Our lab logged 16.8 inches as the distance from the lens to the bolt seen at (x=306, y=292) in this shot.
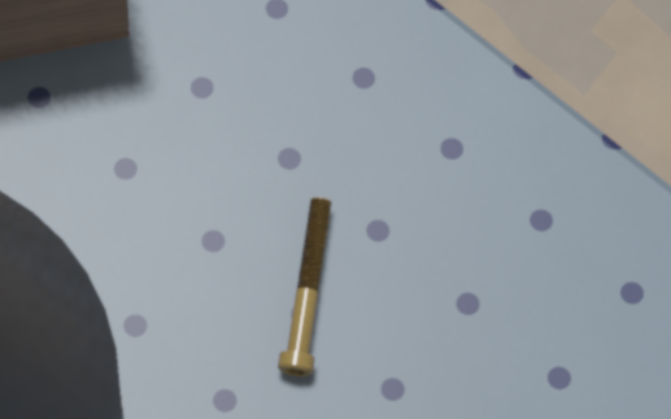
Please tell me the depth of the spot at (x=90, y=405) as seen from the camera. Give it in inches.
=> 11.5
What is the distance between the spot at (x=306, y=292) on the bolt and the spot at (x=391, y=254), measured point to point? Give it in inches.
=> 0.6
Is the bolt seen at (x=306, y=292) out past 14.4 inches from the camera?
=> yep
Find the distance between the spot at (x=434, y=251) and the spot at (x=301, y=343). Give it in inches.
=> 1.1
